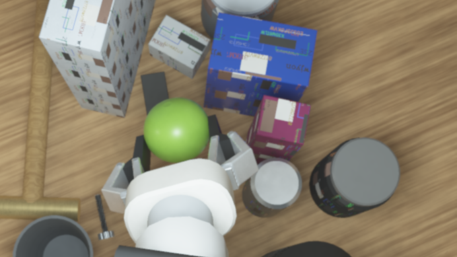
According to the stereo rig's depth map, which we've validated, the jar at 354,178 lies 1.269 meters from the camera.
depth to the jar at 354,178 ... 1.269 meters.
